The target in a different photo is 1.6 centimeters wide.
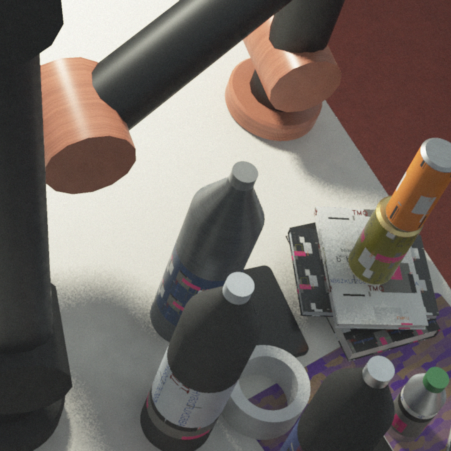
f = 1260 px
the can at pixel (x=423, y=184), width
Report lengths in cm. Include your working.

Depth ≈ 155.6 cm
Edges: (405, 174), (441, 195)
Size in the image = √((441 − 405)² + (195 − 174)²) = 42 px
Actual size = depth × size in the image / focal length = 155.6 × 42 / 1260 = 5.2 cm
